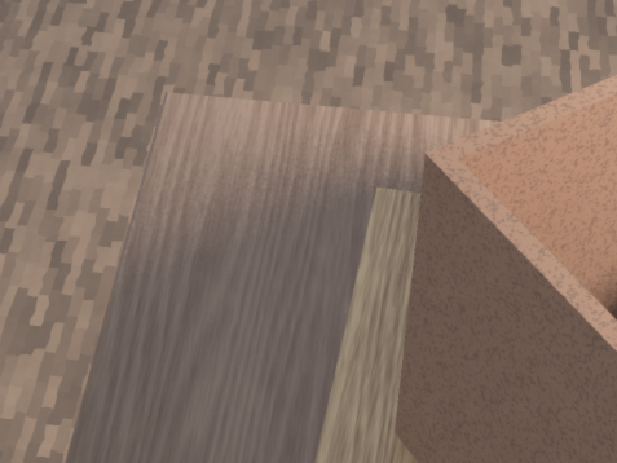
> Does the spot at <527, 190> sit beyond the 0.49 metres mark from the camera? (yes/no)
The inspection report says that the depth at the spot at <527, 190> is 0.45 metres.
no
